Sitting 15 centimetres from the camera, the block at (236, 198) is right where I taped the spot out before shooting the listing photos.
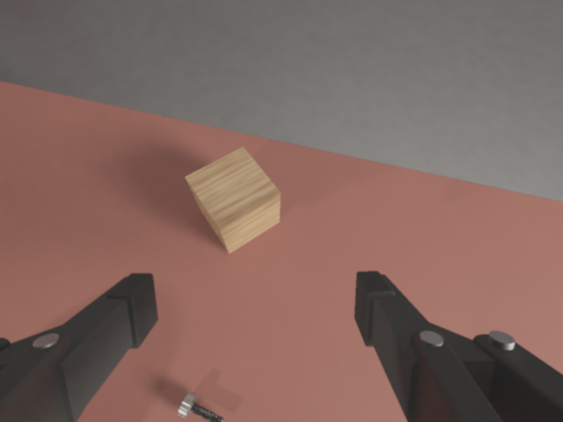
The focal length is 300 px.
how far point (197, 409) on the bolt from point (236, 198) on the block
10 centimetres
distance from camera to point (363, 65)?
It's 131 centimetres away.
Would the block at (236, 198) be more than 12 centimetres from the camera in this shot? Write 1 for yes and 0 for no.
1
